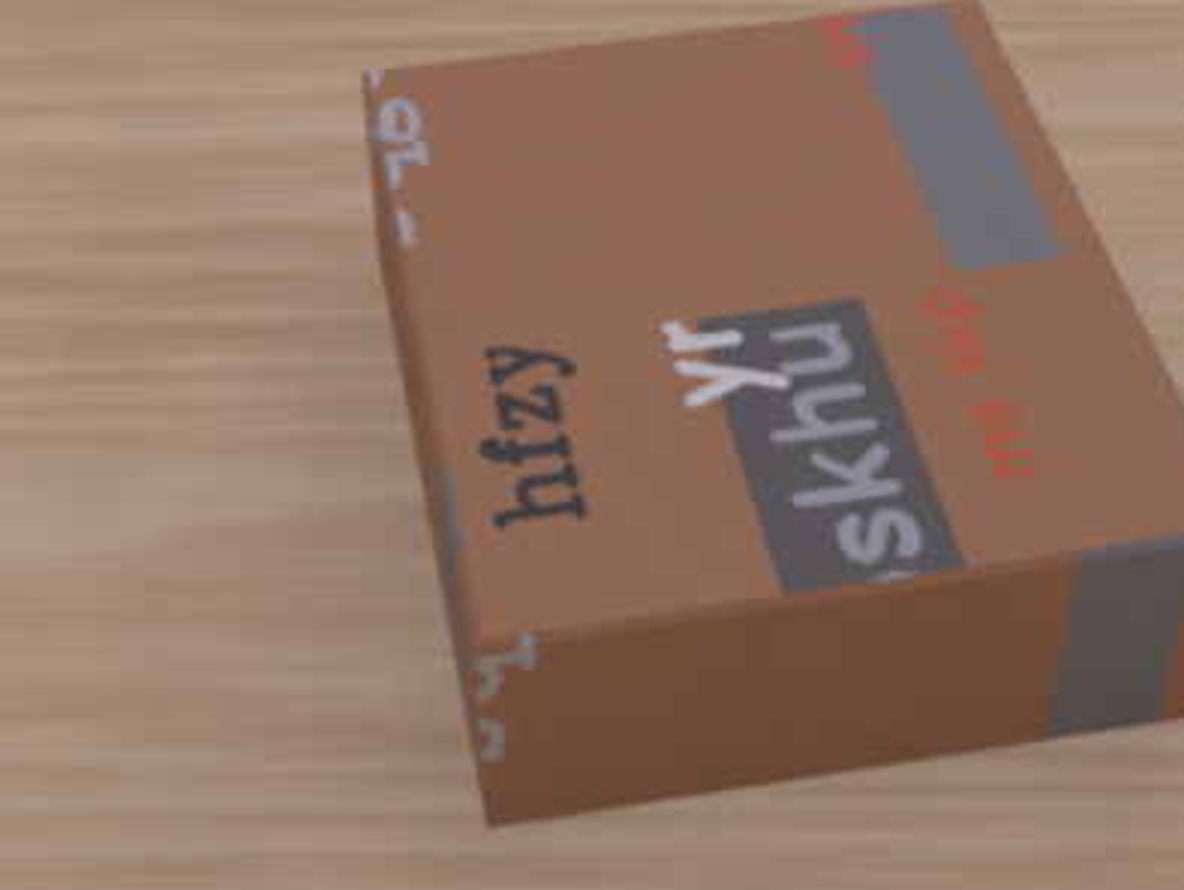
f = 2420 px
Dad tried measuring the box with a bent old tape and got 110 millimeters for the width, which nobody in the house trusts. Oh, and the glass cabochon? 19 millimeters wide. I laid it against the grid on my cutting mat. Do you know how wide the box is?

74 millimeters

